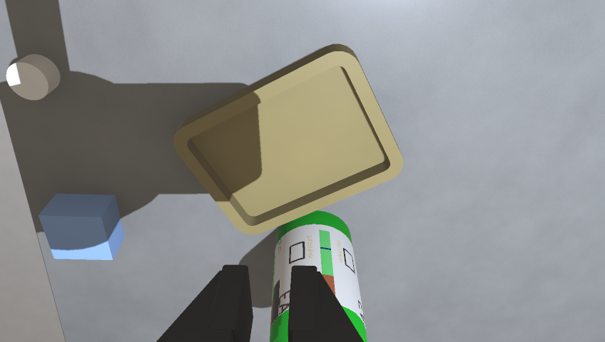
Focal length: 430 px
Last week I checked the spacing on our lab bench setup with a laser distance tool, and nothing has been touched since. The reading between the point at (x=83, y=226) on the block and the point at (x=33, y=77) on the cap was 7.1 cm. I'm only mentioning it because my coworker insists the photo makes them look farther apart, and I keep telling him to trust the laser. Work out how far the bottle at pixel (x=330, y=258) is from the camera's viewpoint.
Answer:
about 19.2 cm
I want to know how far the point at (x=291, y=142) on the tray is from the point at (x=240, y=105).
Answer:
about 3.1 cm
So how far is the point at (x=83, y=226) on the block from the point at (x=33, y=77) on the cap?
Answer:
7.1 cm
